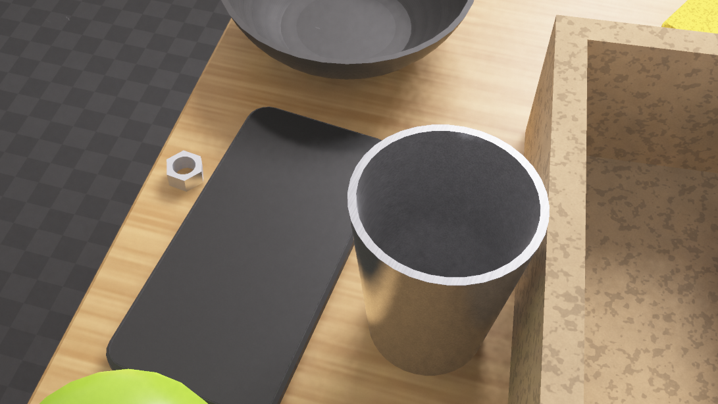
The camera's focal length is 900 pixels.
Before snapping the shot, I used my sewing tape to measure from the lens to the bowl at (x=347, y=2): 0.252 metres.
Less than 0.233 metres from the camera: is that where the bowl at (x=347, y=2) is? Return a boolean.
False
